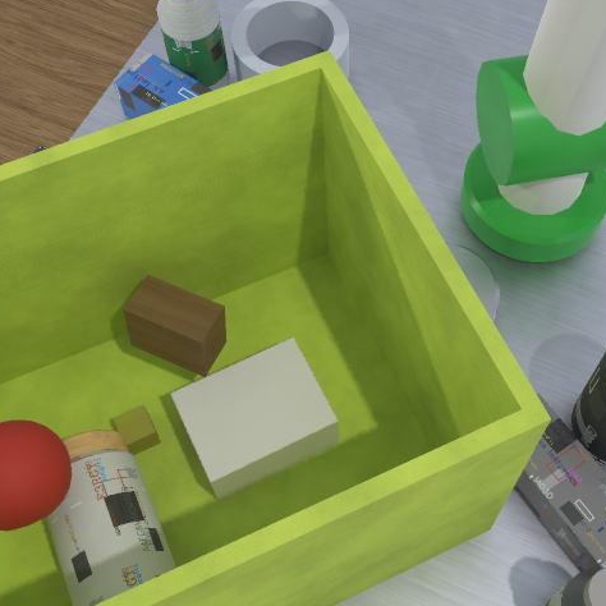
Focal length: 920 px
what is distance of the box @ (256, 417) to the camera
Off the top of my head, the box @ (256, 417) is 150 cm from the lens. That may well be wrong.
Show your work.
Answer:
Actual size ≈ 9.3 cm
Endpoints: (195, 447), (320, 388)
Apparent size = √((320 - 195)² + (447 - 388)²) = 138 px
Depth = focal length · actual size / apparent size = 920 · 9.3 / 138 = 62.0 cm
